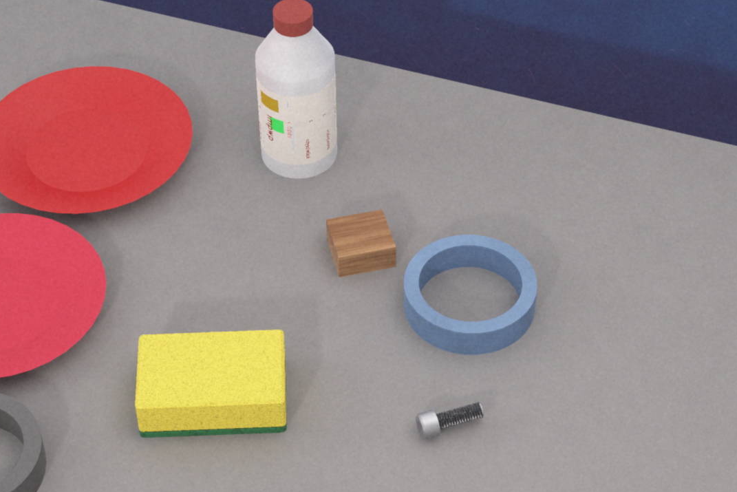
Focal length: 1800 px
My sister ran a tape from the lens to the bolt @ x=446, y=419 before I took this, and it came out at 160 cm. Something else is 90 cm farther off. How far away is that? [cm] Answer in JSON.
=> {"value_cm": 250}
